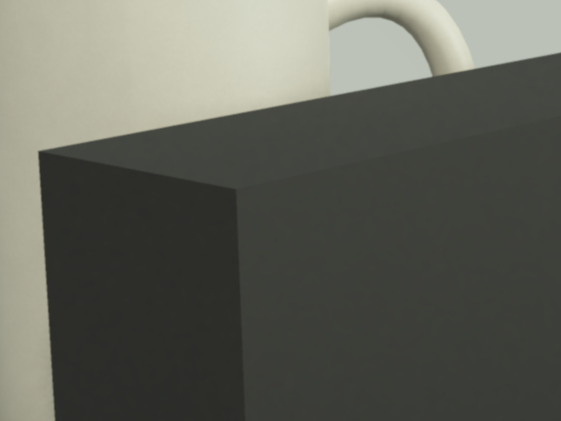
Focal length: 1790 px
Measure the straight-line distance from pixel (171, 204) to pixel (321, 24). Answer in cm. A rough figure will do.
11 centimetres.
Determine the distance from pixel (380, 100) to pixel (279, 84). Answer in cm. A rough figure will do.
3 centimetres.
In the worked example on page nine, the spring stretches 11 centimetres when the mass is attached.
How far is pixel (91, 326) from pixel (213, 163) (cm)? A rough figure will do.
4 centimetres.
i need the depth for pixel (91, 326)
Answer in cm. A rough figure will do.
31 centimetres.
